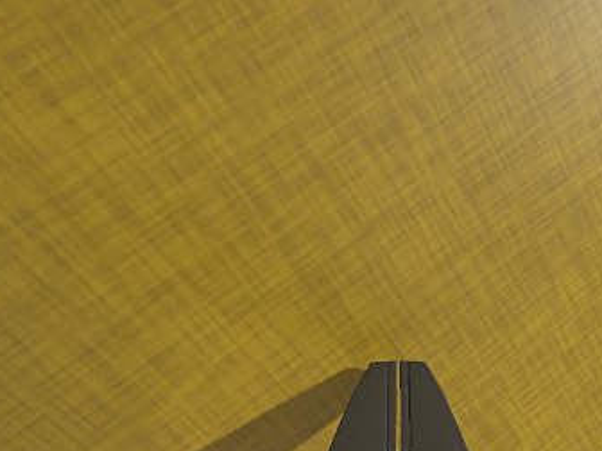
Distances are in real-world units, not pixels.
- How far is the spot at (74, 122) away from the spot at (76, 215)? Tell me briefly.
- Around 1.9 centimetres.
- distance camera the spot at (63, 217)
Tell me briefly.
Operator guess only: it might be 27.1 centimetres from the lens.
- 12.2 centimetres or so.
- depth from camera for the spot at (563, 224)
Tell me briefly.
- Roughly 14.3 centimetres.
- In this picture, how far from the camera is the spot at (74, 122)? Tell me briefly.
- Roughly 12 centimetres.
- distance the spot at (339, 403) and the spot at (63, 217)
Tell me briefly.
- Approximately 7.9 centimetres.
